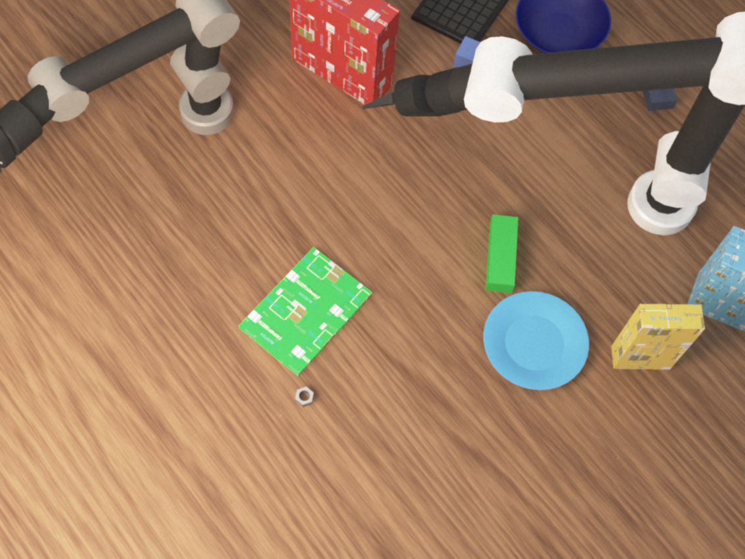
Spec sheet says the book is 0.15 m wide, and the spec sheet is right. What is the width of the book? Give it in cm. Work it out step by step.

Physical size: about 15.0 cm (as stated)
So the width is 15.0 cm.
